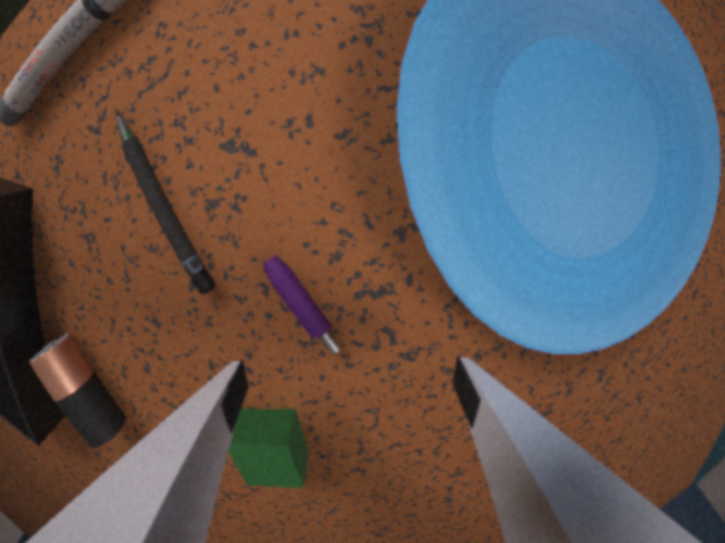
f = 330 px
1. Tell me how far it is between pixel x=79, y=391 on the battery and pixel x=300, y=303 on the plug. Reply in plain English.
About 138 mm apart.
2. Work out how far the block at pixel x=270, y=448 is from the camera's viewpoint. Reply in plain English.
Maybe 127 mm.
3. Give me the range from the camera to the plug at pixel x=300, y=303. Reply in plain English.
Estimated at 121 mm.
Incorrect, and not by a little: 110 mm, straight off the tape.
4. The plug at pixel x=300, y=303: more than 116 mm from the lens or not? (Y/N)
N
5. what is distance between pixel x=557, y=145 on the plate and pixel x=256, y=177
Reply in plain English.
It comes to 106 mm.
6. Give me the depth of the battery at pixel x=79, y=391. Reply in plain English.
111 mm.
